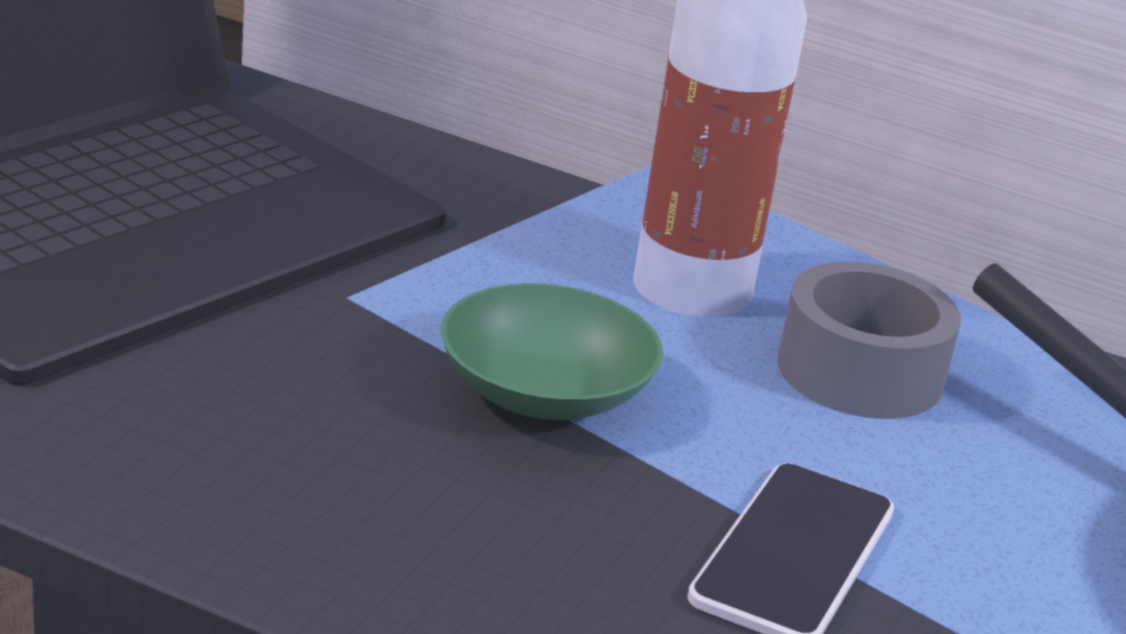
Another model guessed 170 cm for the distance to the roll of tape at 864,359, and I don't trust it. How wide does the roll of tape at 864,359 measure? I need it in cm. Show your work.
Depth ≈ 115.3 cm
Edge pixels: (784, 319), (949, 360)
Apparent size = √((949 − 784)² + (360 − 319)²) = 170 px
Focal length ≈ 1990 px
Real size = depth × apparent size / focal length = 115.3 × 170 / 1990 = 9.8 cm
